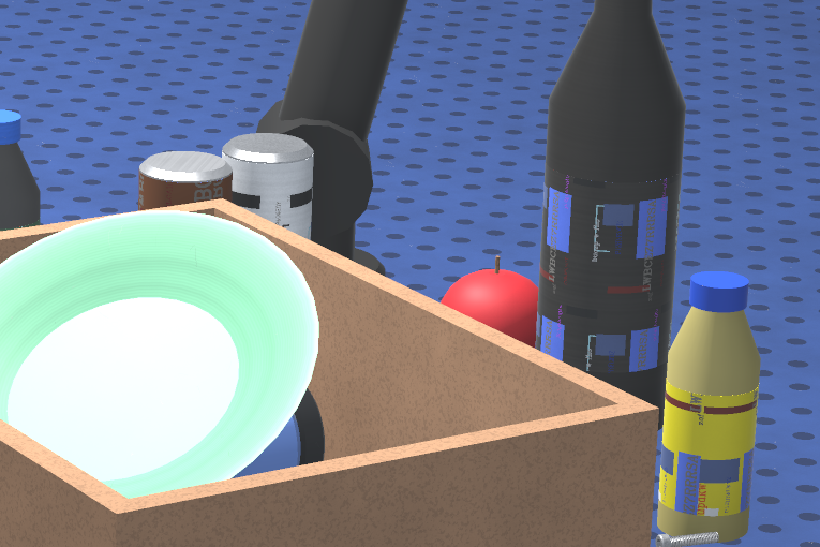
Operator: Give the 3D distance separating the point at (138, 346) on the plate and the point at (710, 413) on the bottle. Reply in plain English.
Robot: That's roughly 1 foot.
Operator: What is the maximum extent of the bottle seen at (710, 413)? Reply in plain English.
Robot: Somewhere around 0.4 feet.
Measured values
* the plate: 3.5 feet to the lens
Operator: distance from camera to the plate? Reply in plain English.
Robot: 3.5 feet, going by the figure you gave.
